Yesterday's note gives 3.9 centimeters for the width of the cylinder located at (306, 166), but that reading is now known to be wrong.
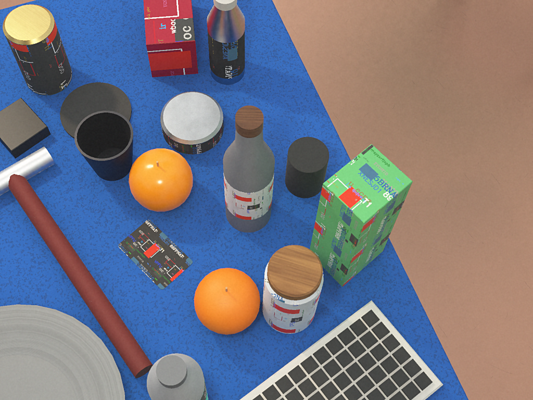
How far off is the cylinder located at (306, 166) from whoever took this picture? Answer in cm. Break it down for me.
Actual size ≈ 5.1 cm
Edge pixels: (286, 165), (326, 169)
Size in pixels = √((326 - 286)² + (169 - 165)²) = 40 px
Focal length ≈ 760 px
Depth = focal length × actual size / size in pixels = 760 × 5.1 / 40 = 96.9 cm
